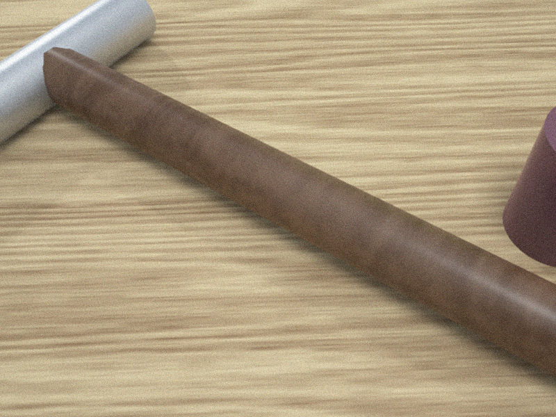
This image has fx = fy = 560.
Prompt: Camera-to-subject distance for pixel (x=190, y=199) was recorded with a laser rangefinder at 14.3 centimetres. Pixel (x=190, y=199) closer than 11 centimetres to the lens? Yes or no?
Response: no

